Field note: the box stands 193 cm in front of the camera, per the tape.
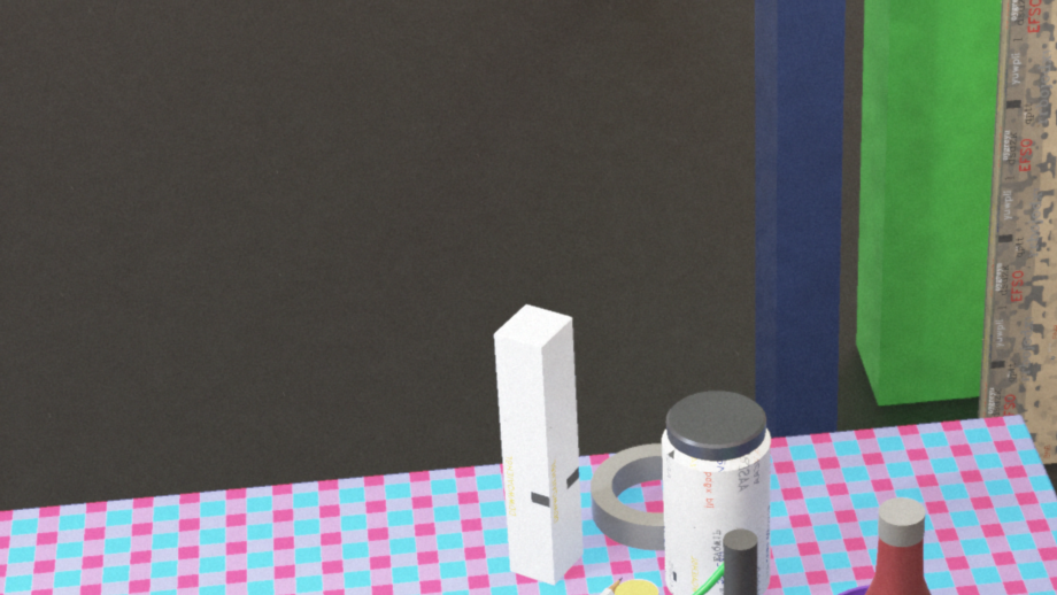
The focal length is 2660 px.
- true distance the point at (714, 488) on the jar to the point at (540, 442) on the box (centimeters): 13
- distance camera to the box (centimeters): 193
